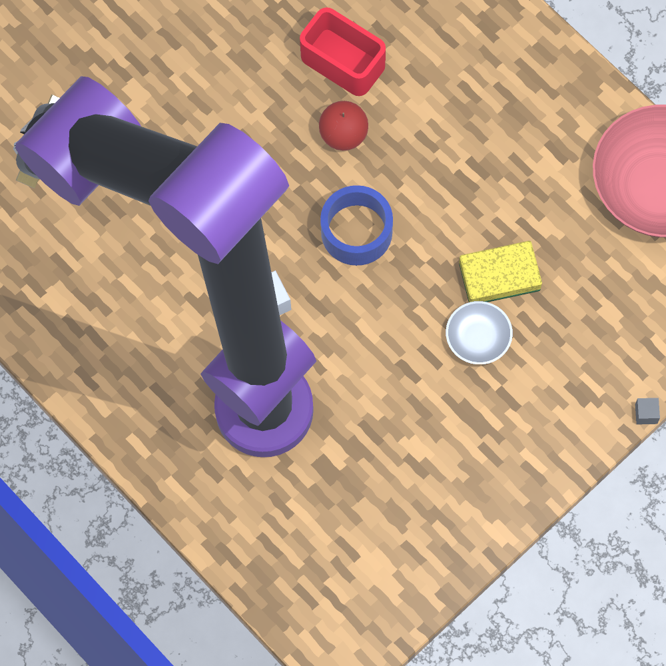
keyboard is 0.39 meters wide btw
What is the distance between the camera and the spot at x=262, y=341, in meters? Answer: Approximately 2.69 meters
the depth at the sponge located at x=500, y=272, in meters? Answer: Approximately 3.07 meters
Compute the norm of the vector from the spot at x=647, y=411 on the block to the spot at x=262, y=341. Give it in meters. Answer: Approximately 0.59 meters
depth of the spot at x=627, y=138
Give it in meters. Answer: Approximately 3.13 meters
